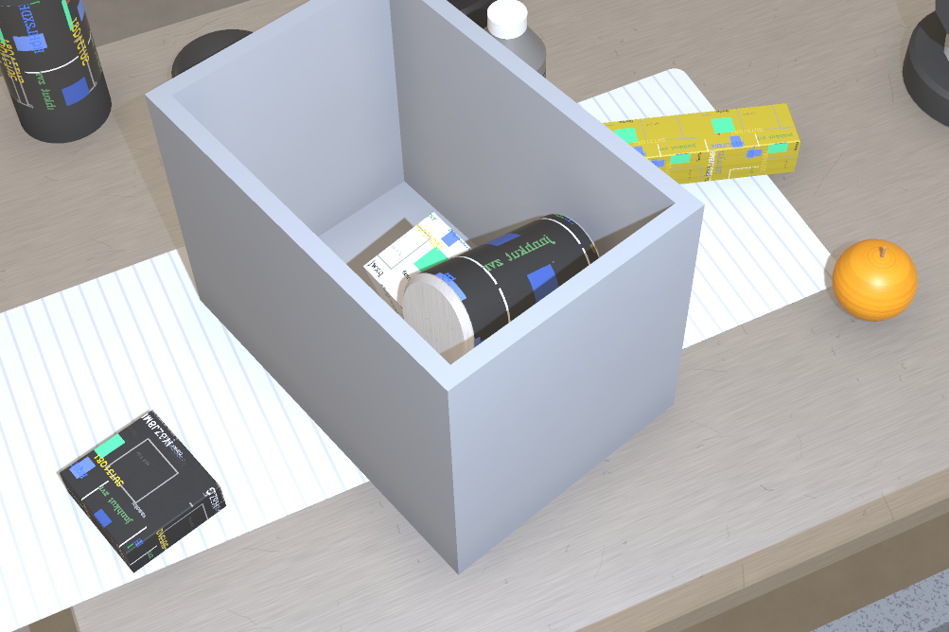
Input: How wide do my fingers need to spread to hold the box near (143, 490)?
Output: ~7.7cm
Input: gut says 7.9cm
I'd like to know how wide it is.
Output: ~7.7cm
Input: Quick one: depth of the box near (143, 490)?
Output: ~100.8cm
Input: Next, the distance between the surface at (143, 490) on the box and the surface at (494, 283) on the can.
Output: ~28.1cm
